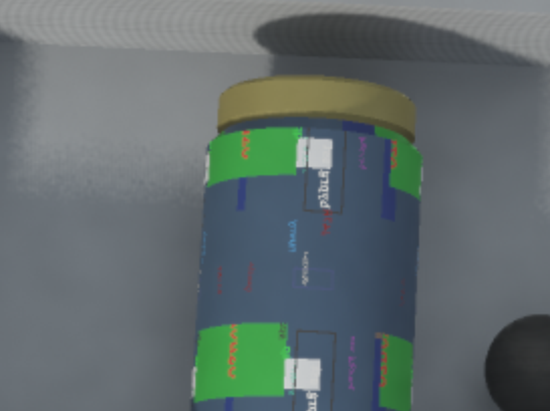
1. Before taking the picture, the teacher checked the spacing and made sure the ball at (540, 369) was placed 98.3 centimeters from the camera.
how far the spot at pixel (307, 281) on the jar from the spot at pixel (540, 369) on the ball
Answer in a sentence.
Taking depth into account, the spot at pixel (307, 281) on the jar and the spot at pixel (540, 369) on the ball are 9.2 centimeters apart.
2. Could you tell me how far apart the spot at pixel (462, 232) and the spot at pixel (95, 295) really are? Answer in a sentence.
The 3D distance between the spot at pixel (462, 232) and the spot at pixel (95, 295) comes to 13.6 centimeters.
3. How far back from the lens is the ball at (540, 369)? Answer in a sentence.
Relative to the camera, the ball at (540, 369) sits at a depth of 98.3 centimeters.
